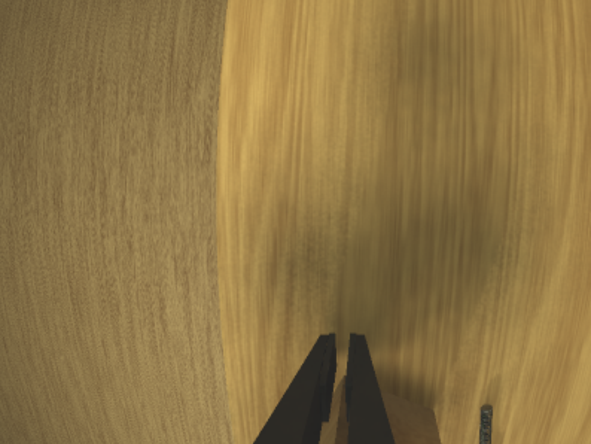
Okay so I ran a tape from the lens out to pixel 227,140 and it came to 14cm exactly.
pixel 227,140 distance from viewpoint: 14cm
